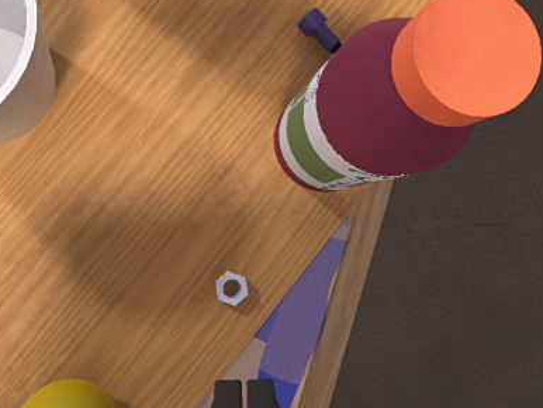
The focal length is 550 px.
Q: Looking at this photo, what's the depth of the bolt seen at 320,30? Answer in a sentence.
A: Seen from the camera, the bolt seen at 320,30 lies at a depth of 25 cm.
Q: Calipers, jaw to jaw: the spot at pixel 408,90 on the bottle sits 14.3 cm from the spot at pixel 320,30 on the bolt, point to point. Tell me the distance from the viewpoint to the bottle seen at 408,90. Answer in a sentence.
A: Seen from the camera, the bottle seen at 408,90 lies at a depth of 14.2 cm.
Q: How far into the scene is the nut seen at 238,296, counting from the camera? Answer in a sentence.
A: The nut seen at 238,296 is at a depth of 26.4 cm.
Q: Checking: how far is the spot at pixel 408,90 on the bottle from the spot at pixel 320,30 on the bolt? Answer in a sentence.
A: From the spot at pixel 408,90 on the bottle to the spot at pixel 320,30 on the bolt it is 14.3 cm.
